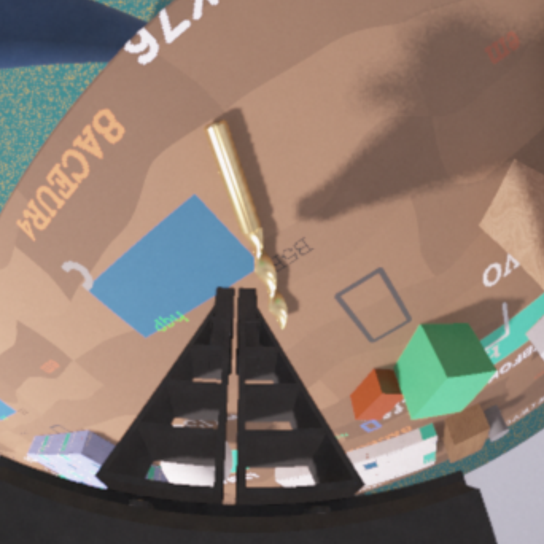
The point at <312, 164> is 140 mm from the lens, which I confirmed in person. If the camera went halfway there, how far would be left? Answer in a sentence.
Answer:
Going by the figure you gave, it's 70 mm.
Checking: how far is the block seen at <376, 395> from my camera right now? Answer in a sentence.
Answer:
The camera sees the block seen at <376, 395> at a depth of 220 mm.
